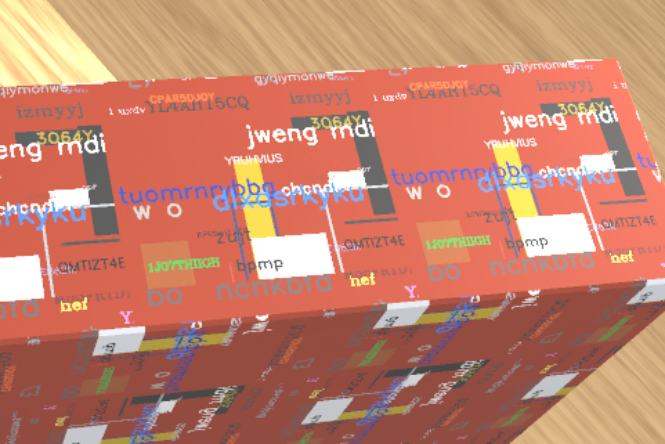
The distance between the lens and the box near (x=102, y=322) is 23 centimetres.
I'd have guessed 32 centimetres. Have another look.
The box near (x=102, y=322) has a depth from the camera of 23 centimetres.
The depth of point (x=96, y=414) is 27 centimetres.
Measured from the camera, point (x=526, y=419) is 34 centimetres away.
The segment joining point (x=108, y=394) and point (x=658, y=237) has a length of 11 centimetres.
